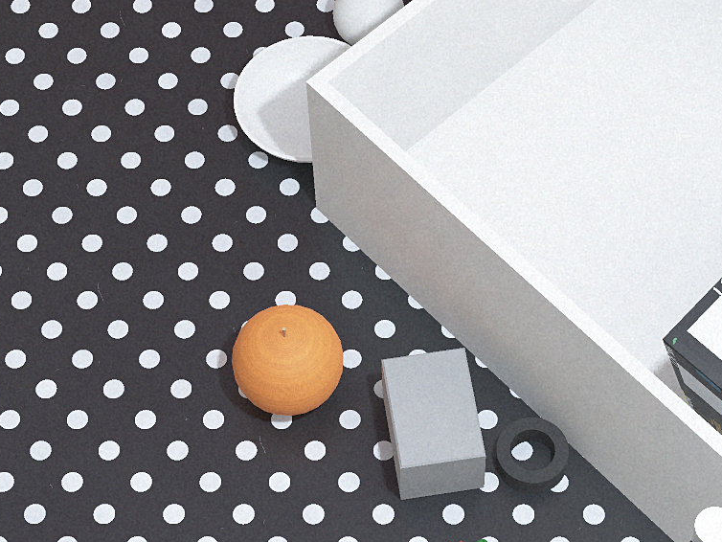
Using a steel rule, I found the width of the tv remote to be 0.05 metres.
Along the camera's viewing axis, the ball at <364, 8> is 1.72 metres out.
